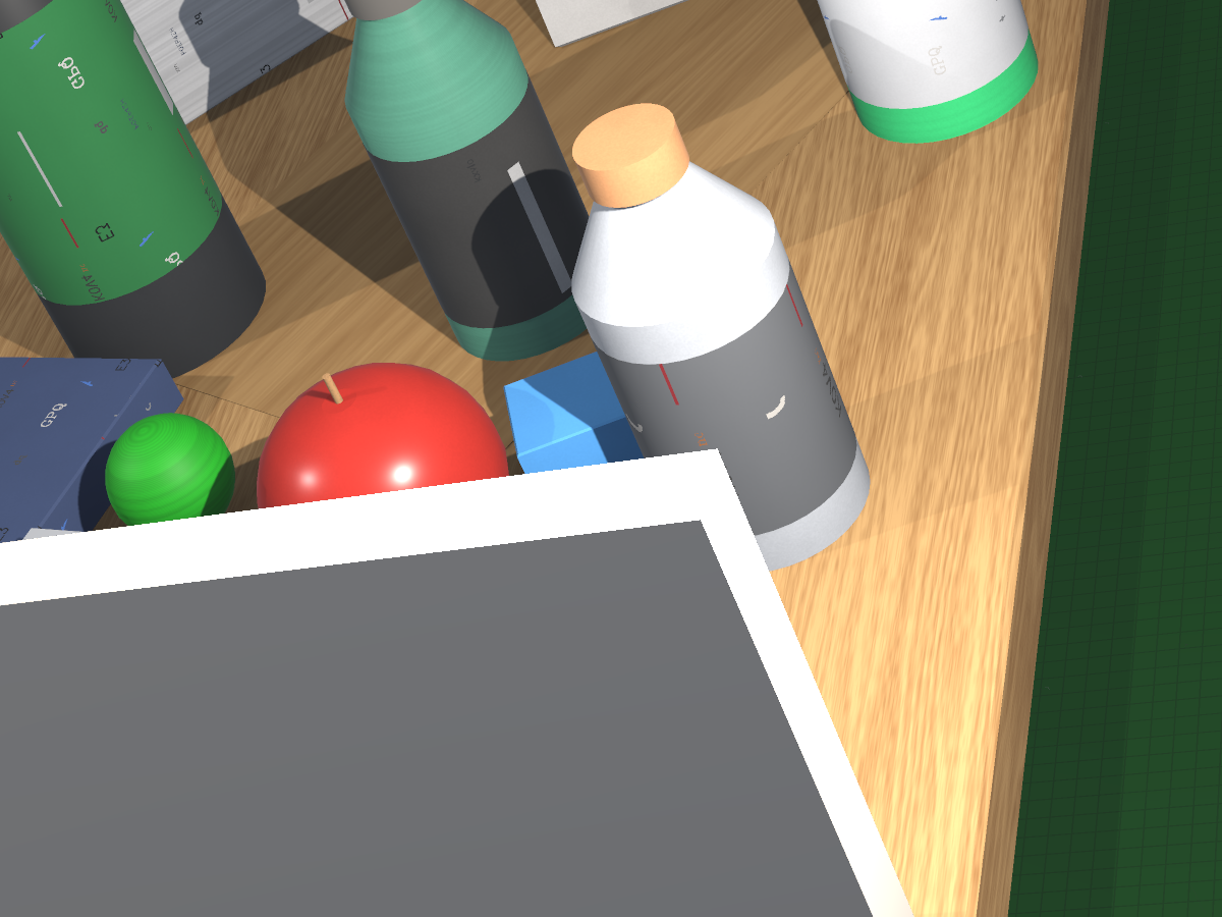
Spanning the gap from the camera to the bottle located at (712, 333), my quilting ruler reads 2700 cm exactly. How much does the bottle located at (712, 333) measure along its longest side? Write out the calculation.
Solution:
2700 cm can't be right, so I'll go by the picture.
Depth: about 83.9 cm
Endpoints: (614, 110), (795, 563)
Apparent size = sqrt((795 - 614)^2 + (563 - 110)^2) = 488 px
Focal length: about 2920 px
True size = depth * apparent size / focal length = 83.9 * 488 / 2920 = 14.0 cm
